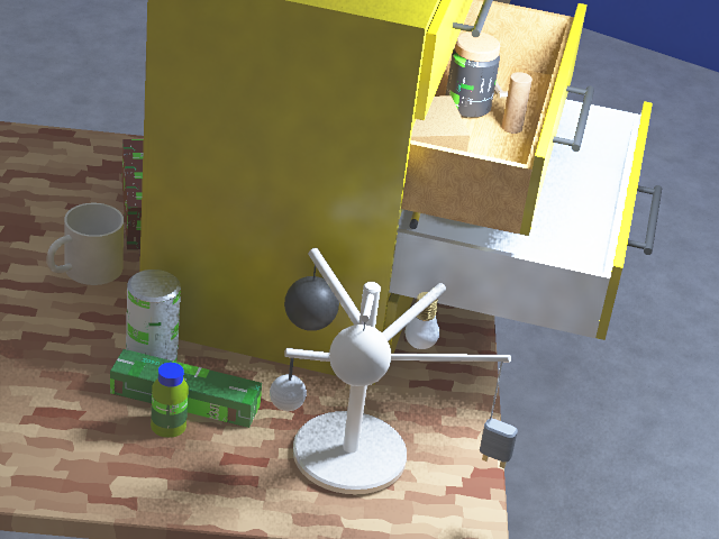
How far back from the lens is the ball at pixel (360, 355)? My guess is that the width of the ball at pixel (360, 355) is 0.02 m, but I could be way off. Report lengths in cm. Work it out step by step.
Physical span ≈ 6.5 cm
Endpoints: (338, 376), (381, 333)
Apparent span = √((381 - 338)² + (376 - 333)²) = 61 px
Focal length ≈ 1640 px
Distance from the camera = focal length × physical span / apparent span = 1640 × 6.5 / 61 = 174.8 cm
